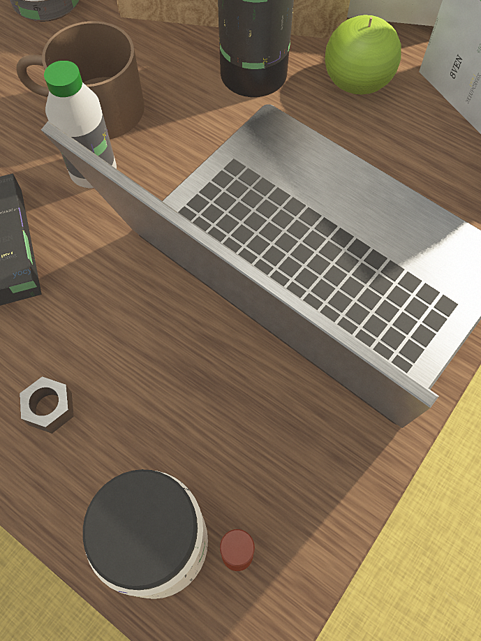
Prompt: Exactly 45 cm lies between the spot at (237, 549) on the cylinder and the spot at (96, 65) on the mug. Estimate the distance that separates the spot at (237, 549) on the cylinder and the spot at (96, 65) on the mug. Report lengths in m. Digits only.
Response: 0.45

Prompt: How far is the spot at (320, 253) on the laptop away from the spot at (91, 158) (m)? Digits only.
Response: 0.217

